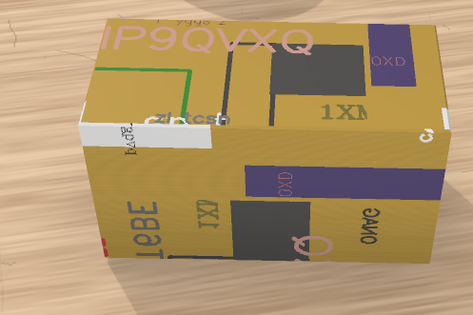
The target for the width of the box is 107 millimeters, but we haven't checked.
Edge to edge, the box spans 127 millimeters.
